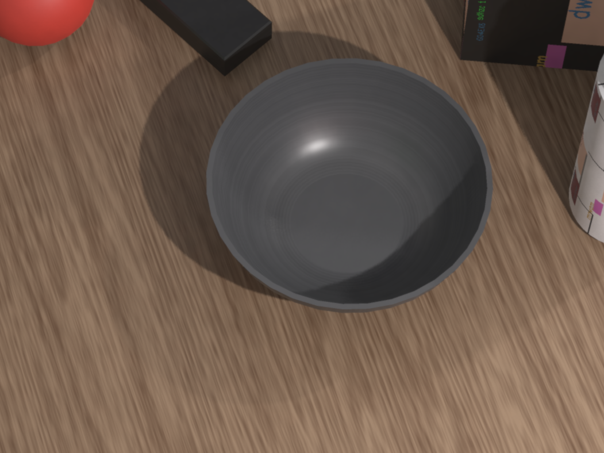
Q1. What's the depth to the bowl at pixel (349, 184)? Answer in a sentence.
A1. The camera is separated from the bowl at pixel (349, 184) by 1.3 meters.

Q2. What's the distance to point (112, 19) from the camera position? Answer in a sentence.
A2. The z-distance from the camera to point (112, 19) is 1.35 meters.

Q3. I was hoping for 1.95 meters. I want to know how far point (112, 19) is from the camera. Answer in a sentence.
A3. Measured from the camera, point (112, 19) is 1.35 meters away.

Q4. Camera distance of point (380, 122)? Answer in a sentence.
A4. Point (380, 122) sits 1.3 meters from the camera.

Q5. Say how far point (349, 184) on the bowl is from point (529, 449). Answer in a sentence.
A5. A straight line from point (349, 184) on the bowl to point (529, 449) would be 0.18 meters long.

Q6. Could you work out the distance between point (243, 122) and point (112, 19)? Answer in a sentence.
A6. In the real scene, point (243, 122) and point (112, 19) are separated by 0.12 meters, point to point.

